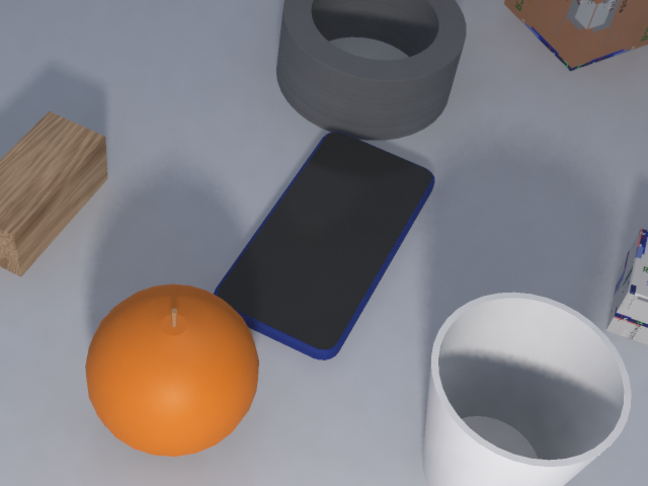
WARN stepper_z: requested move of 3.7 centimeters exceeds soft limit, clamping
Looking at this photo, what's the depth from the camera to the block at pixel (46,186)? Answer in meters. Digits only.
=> 0.541
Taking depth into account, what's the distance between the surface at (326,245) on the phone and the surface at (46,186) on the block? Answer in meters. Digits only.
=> 0.147
